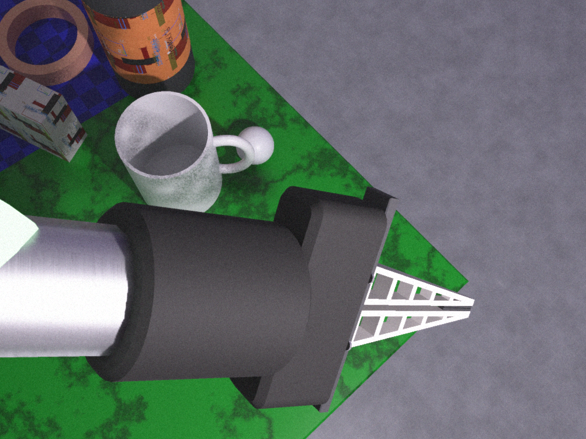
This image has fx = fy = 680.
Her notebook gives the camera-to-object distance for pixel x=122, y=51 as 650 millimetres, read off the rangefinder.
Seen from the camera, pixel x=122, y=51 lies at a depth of 650 millimetres.
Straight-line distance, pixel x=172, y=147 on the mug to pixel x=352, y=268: 464 millimetres.
